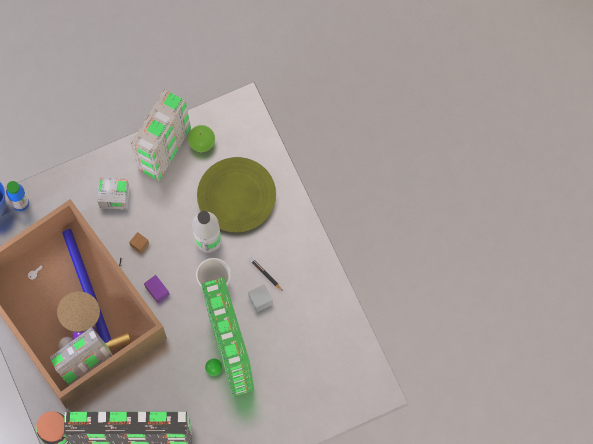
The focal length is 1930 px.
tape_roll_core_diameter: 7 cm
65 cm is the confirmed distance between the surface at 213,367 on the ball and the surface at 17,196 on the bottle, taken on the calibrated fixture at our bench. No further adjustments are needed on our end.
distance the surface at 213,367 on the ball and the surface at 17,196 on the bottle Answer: Taking depth into account, the surface at 213,367 on the ball and the surface at 17,196 on the bottle are 65 cm apart.
